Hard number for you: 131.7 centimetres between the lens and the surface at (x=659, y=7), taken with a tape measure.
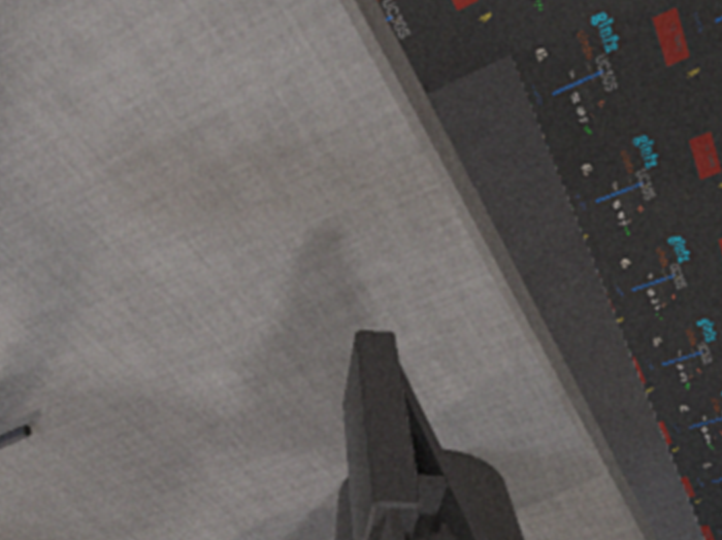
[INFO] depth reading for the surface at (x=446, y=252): 22.7 centimetres.
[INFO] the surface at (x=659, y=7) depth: 131.7 centimetres.
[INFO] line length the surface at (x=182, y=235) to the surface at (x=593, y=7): 122.6 centimetres.
